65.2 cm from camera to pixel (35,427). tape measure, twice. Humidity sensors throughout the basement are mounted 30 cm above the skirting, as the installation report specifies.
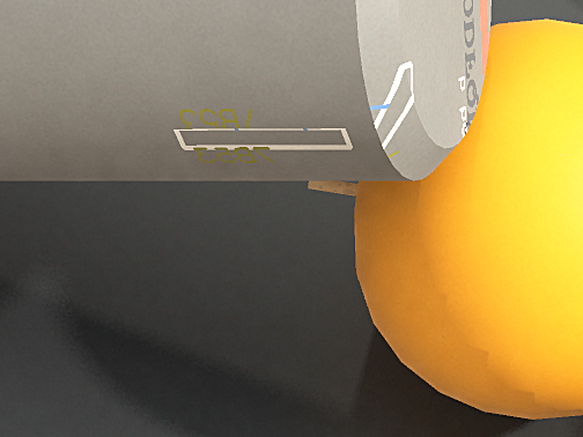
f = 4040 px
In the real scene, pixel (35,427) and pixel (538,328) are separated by 9.3 cm, point to point.
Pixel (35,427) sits 65.2 cm from the camera.
